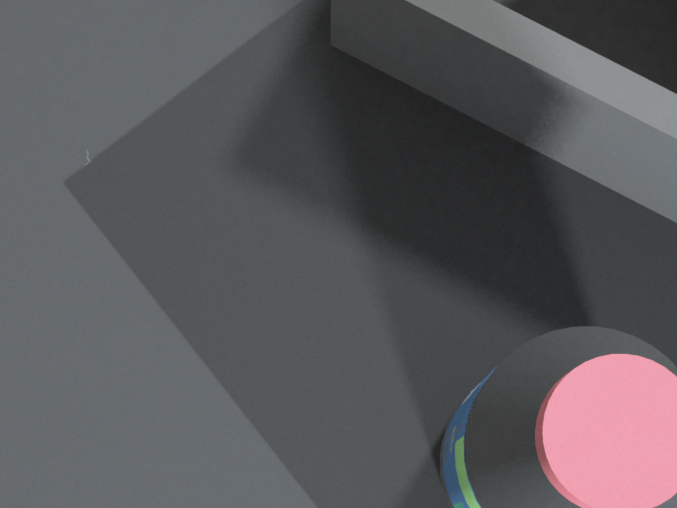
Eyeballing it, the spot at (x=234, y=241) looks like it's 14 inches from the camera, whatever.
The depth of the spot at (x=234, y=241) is 20.2 inches.
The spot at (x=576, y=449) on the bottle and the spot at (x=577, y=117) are 5.1 inches apart.
